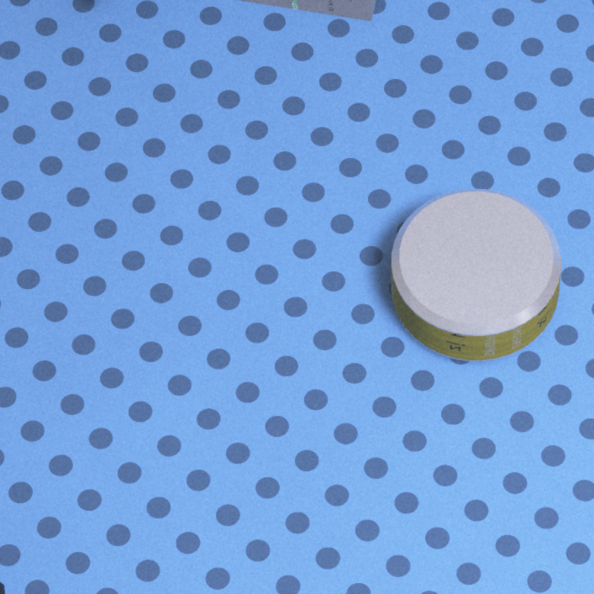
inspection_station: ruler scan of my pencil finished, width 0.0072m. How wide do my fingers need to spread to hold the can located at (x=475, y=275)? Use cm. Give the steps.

Depth ≈ 169.5 cm
Edges: (391, 275), (559, 275)
Apparent size = 559 - 391 = 168 px
Focal length ≈ 3400 px
Physical size = depth * apparent size / focal length = 169.5 * 168 / 3400 = 8.4 cm
